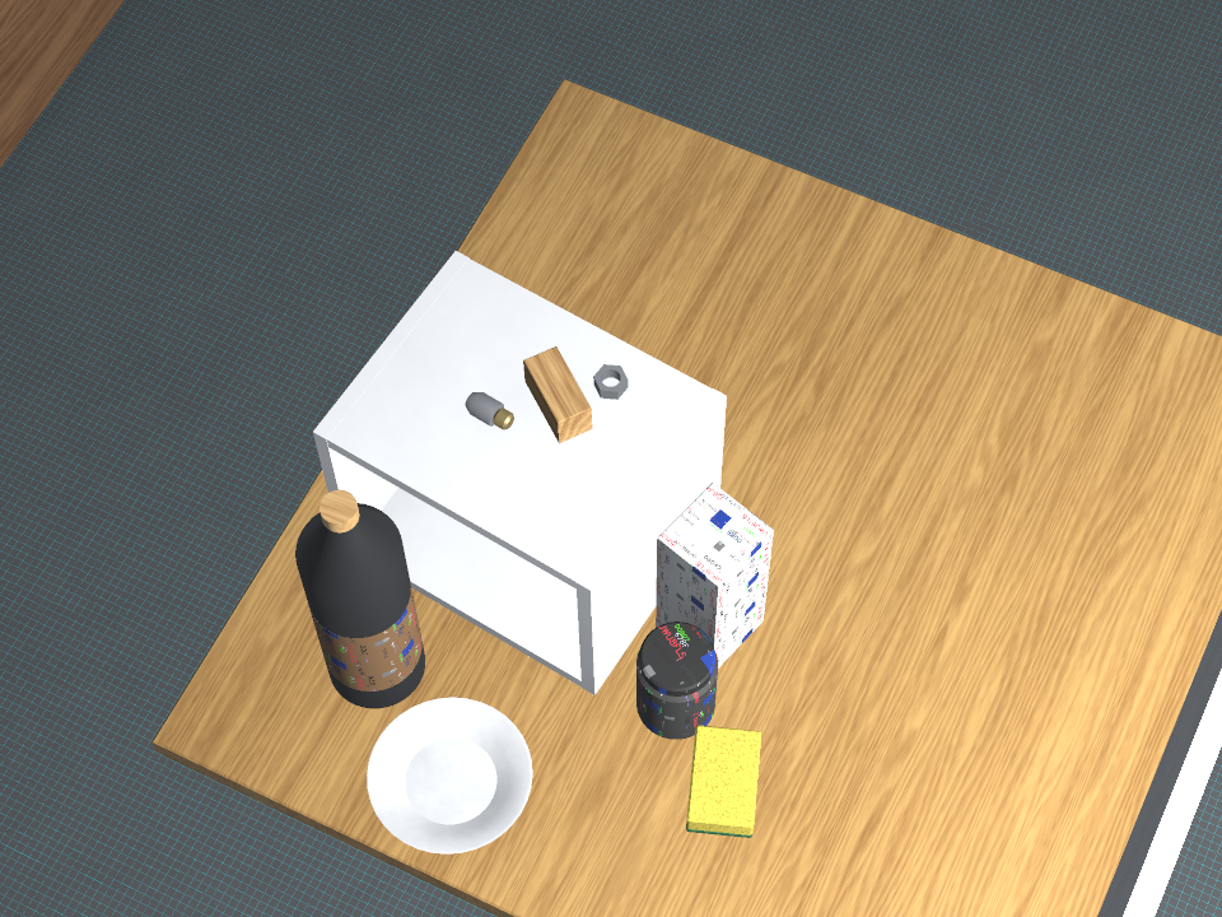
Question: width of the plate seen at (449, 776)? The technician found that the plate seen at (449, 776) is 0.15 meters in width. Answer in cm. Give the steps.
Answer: Physical size ≈ 15.0 cm, as given
So the width is 15.0 cm.
